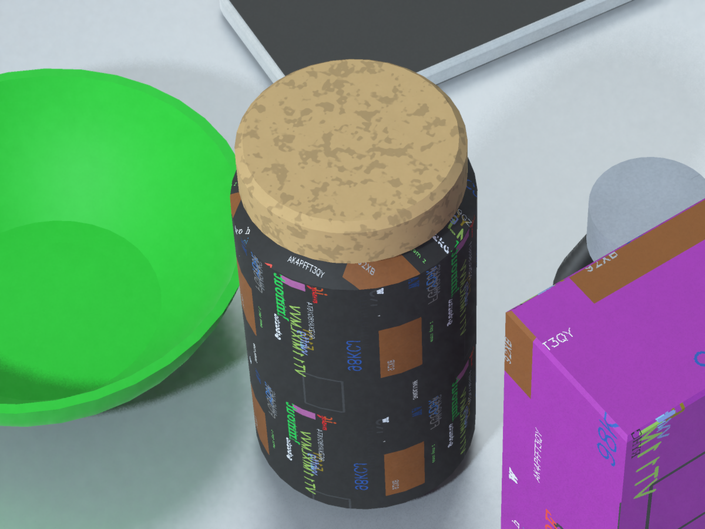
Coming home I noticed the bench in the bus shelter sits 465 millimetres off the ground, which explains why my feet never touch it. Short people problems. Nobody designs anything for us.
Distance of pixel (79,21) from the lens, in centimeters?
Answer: approx. 77.4 centimeters
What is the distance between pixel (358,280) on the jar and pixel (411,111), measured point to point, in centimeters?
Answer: approx. 4.3 centimeters
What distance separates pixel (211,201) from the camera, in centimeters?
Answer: approx. 69.3 centimeters
